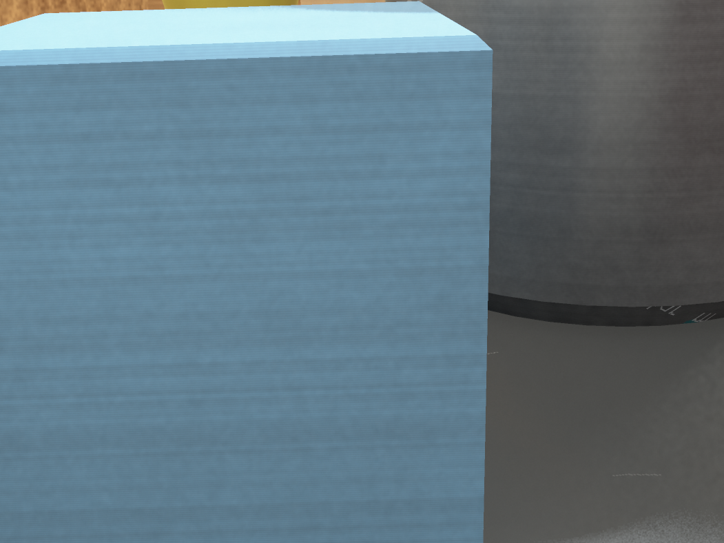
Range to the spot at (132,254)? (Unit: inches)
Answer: 4.3 inches
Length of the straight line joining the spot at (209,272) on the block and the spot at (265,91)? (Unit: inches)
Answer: 0.8 inches
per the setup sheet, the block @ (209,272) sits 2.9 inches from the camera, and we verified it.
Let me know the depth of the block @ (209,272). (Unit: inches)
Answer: 2.9 inches
